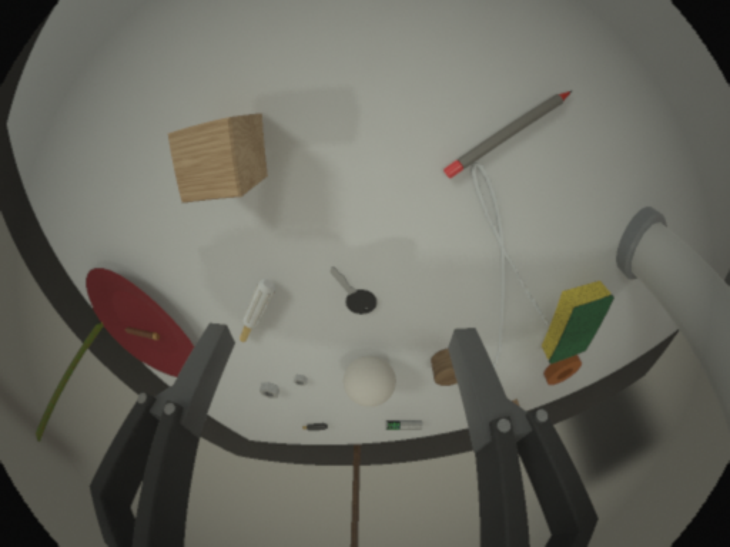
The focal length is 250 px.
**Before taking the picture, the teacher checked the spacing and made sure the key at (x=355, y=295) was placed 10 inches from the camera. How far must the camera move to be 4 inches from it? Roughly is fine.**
6 inches.

